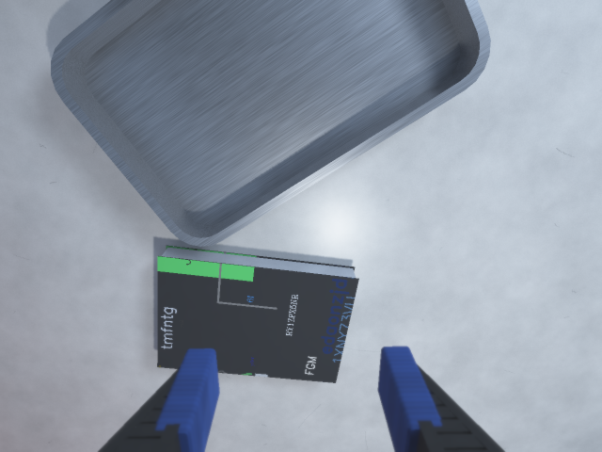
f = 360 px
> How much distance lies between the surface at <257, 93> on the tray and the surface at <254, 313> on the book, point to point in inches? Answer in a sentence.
The distance from the surface at <257, 93> on the tray to the surface at <254, 313> on the book is 7.8 inches.
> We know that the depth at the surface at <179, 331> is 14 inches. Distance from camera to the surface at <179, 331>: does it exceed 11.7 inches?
yes
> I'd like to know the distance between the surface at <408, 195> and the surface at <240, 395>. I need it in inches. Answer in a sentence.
The surface at <408, 195> and the surface at <240, 395> are 11.5 inches apart.
